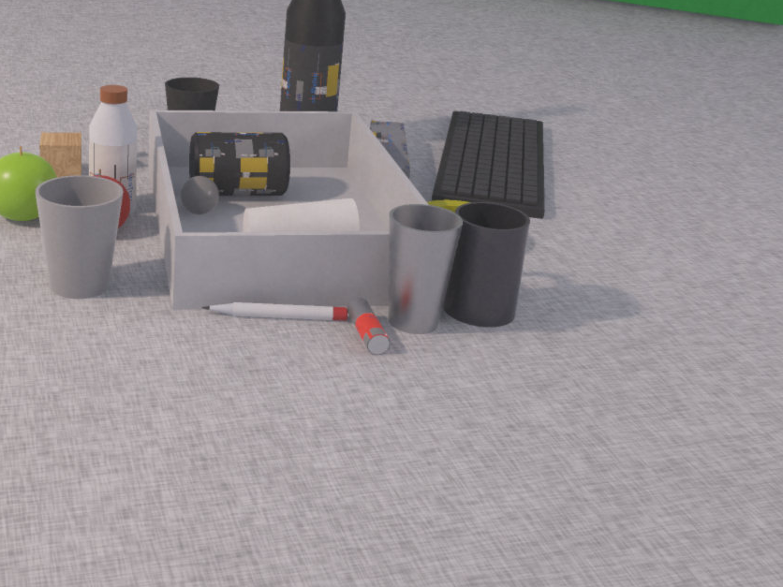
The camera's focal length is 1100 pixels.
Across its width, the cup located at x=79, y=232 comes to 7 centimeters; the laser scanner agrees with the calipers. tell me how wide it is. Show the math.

Actual size = 7.0 cm (given)
Answer: 7.0 cm
